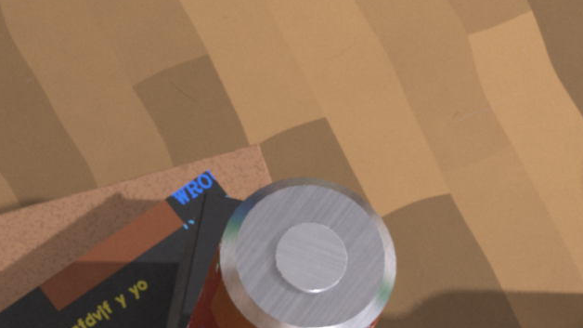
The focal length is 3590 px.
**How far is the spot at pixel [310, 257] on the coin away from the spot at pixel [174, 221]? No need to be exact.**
Approx. 0.23 m.

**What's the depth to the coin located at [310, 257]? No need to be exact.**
Approx. 1.06 m.

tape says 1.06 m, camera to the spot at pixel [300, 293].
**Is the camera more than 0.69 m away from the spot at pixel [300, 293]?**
Yep.

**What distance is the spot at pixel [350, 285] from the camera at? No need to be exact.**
Approx. 1.06 m.

